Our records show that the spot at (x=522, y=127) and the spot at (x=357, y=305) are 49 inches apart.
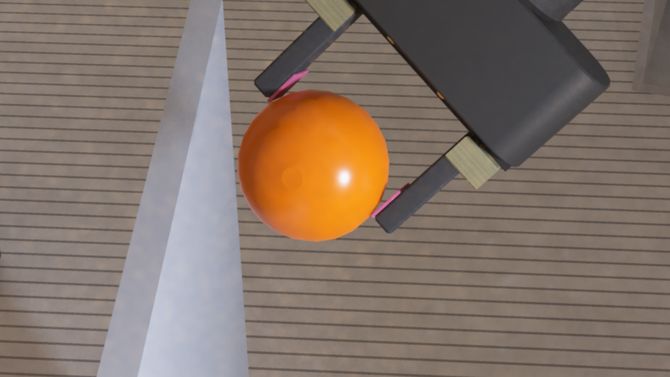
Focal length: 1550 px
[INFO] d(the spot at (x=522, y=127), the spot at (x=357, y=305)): 49 inches
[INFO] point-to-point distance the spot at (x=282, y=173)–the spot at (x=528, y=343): 47 inches
